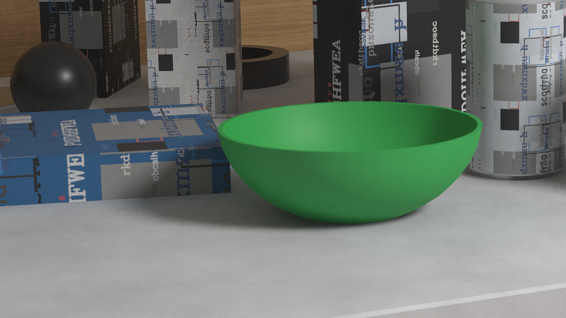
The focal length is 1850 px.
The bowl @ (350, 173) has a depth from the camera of 1.067 m.
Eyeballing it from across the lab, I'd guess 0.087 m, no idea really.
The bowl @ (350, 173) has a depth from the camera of 1.067 m.
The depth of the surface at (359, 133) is 1.215 m.
